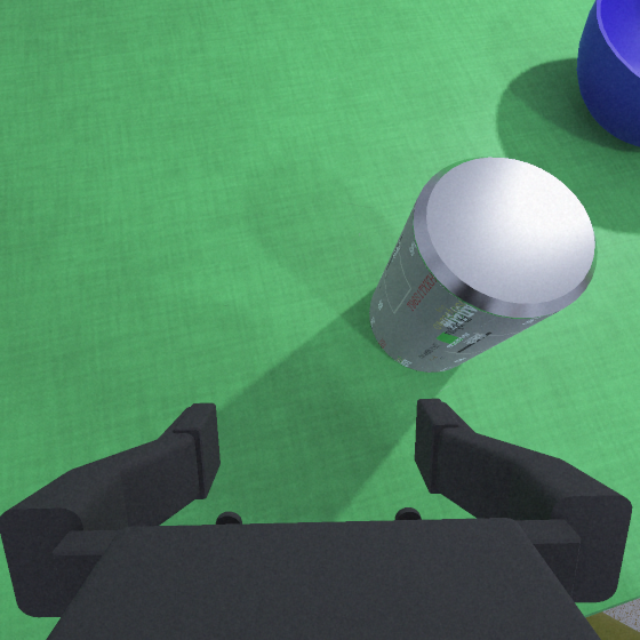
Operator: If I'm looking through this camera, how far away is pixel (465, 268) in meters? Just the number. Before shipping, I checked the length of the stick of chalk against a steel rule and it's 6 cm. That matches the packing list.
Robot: 0.137
